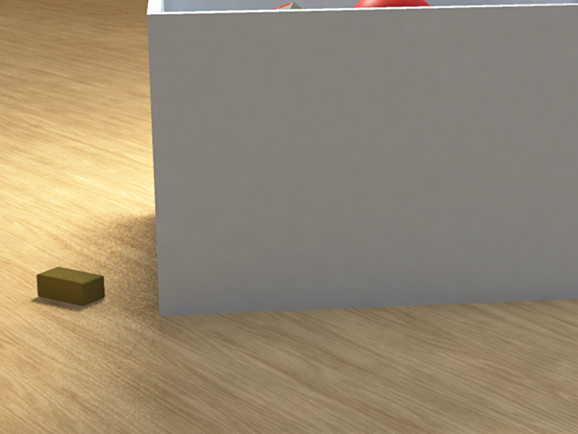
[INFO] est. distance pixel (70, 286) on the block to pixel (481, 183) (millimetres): 316
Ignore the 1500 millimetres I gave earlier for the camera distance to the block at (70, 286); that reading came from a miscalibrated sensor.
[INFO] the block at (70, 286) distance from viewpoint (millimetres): 1037
